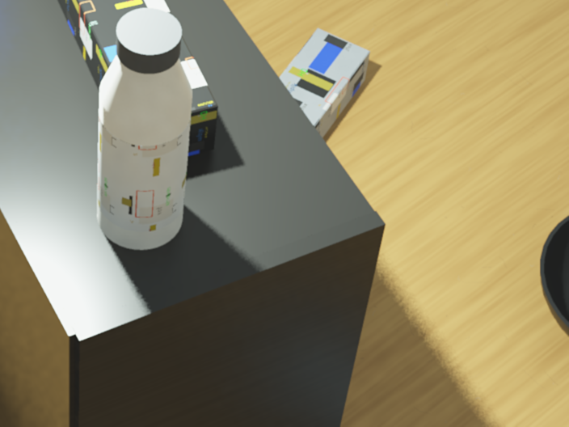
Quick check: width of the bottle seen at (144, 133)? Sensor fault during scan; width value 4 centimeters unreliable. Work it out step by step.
Depth ≈ 81.7 cm
Edges: (99, 127), (189, 130)
Size in pixels = √((189 − 99)² + (130 − 127)²) = 90 px
Focal length ≈ 1700 px
True size = depth × size in pixels ÷ focal length = 81.7 × 90 ÷ 1700 = 4.3 cm
